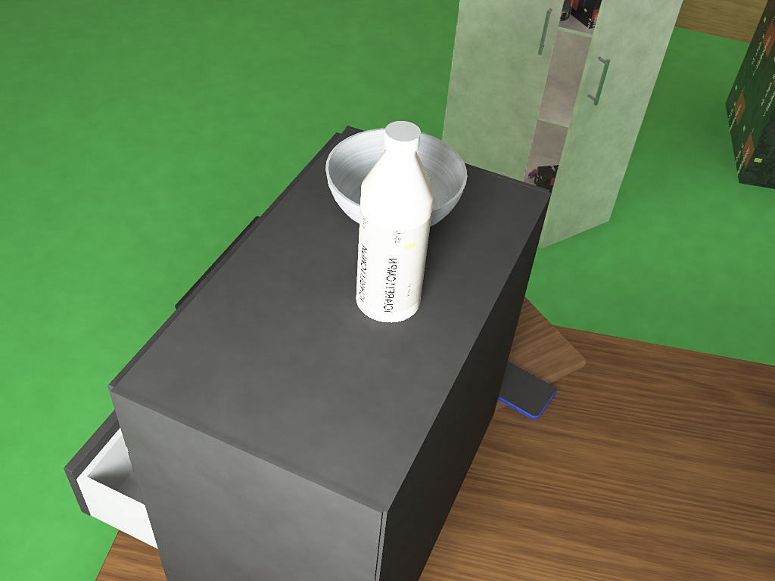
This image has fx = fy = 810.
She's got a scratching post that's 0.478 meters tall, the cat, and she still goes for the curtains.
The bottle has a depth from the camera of 0.717 meters.
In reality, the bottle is 0.063 meters wide.
